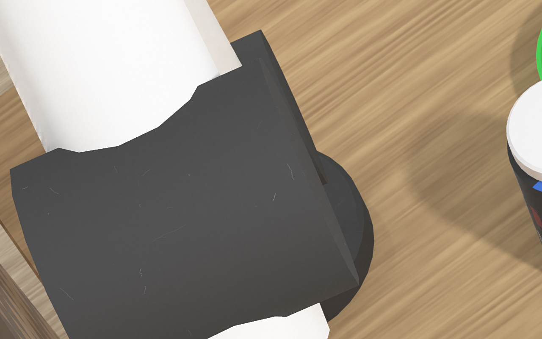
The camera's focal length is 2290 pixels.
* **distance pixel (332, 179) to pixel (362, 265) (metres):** 0.06
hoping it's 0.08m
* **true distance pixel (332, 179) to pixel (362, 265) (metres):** 0.06
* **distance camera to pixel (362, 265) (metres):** 1.51
